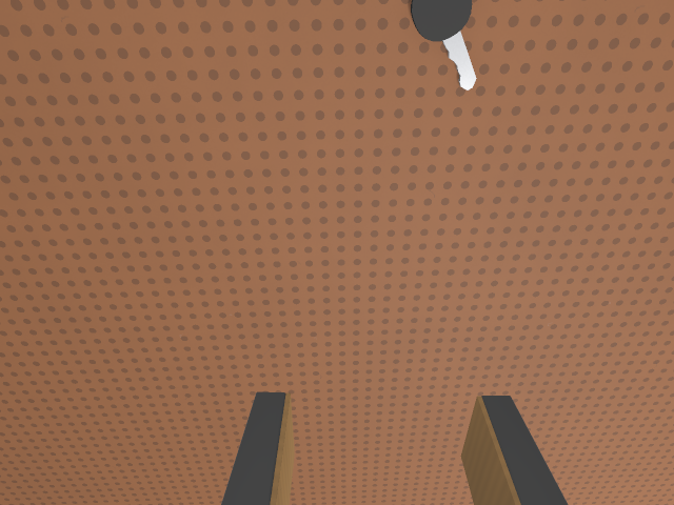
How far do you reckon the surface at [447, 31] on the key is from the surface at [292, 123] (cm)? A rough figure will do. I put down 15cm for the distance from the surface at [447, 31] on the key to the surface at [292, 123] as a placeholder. About 8cm.
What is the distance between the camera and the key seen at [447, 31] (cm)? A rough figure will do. About 18cm.
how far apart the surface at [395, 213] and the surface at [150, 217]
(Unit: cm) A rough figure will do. About 14cm.
